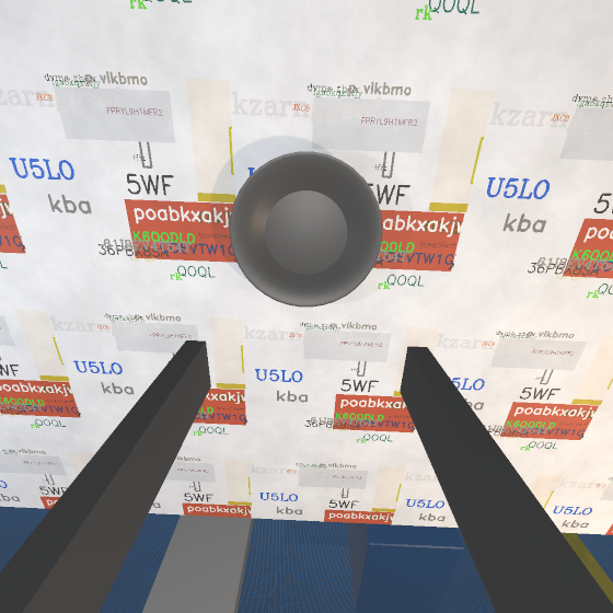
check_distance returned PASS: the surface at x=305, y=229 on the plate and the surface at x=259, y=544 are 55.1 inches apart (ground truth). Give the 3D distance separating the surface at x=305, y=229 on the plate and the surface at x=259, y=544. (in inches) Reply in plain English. Using the given value, 55.1 inches.
